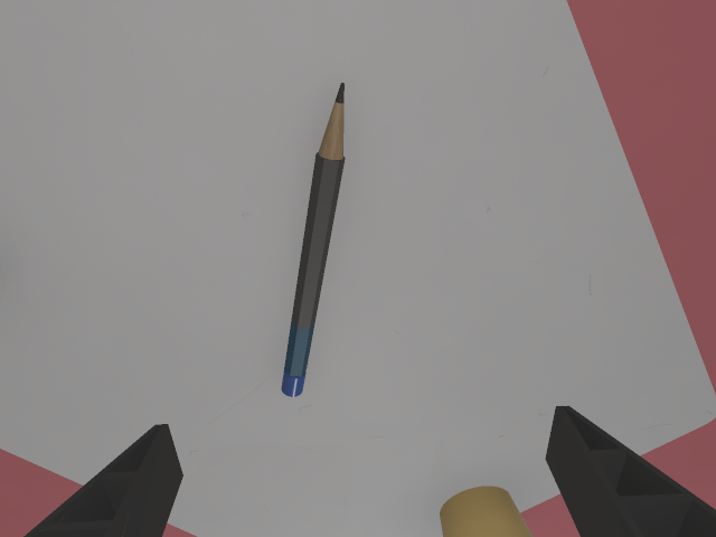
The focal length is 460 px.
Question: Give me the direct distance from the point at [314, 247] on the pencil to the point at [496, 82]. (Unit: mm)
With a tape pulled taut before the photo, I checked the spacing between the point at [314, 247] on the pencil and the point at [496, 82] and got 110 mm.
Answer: 110 mm

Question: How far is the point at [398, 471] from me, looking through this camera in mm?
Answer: around 354 mm

